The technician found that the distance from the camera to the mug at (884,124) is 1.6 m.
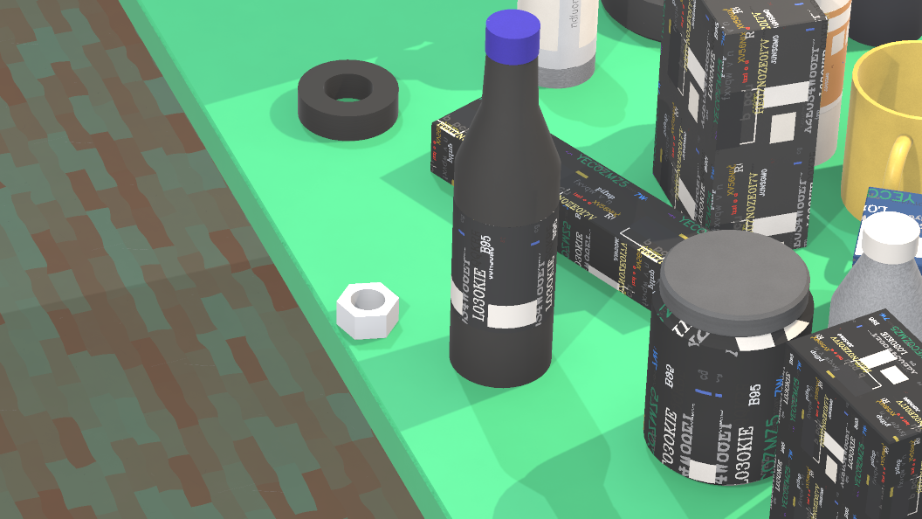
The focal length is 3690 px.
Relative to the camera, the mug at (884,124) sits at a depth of 1.6 m.
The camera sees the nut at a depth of 1.56 m.
